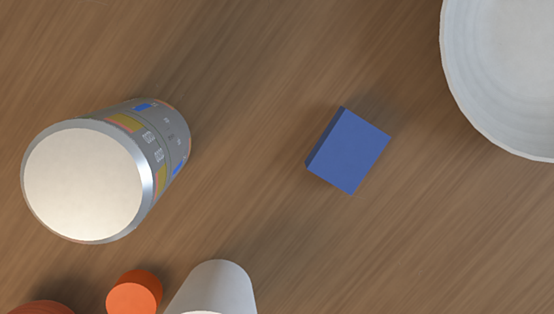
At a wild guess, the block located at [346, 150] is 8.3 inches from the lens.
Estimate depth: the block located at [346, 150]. around 12.3 inches
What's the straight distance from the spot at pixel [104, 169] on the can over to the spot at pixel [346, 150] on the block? around 6.7 inches
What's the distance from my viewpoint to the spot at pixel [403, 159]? around 13.3 inches
